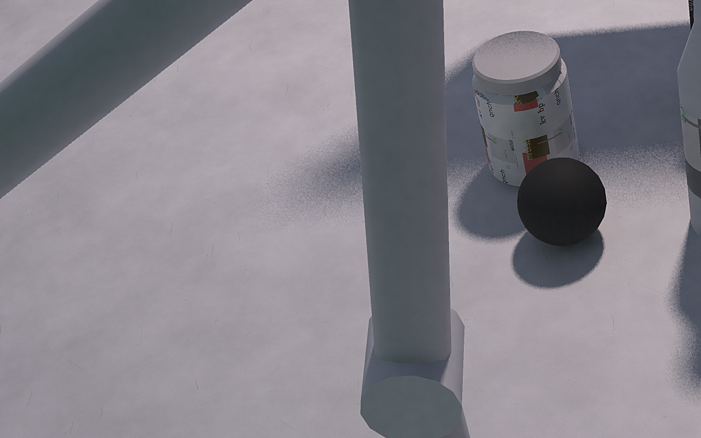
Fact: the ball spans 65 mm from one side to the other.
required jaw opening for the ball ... 65 mm
